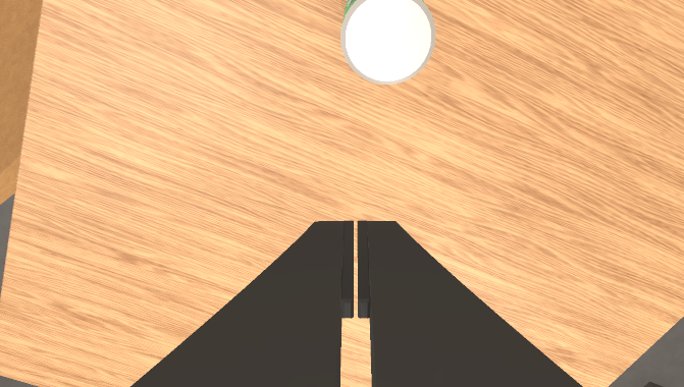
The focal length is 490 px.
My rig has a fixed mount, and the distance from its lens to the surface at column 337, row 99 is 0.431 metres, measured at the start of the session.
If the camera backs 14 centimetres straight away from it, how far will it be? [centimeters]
57.1 centimetres
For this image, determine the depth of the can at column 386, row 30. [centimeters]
31.1 centimetres
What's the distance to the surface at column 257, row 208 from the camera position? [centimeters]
49.1 centimetres
